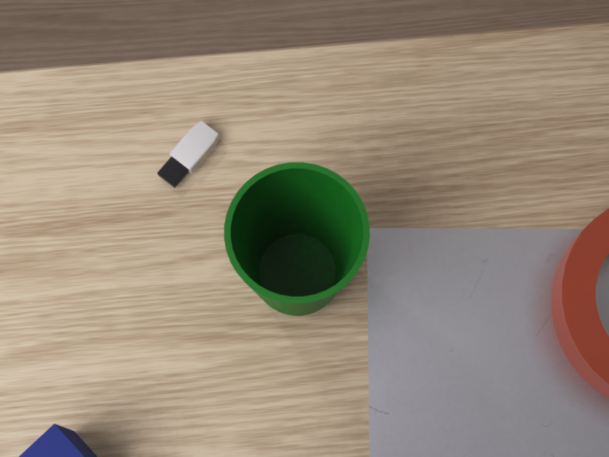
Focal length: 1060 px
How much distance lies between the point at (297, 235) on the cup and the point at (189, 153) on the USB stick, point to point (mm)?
73
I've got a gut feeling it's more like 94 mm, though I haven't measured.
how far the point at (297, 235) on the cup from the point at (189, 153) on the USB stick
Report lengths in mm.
73
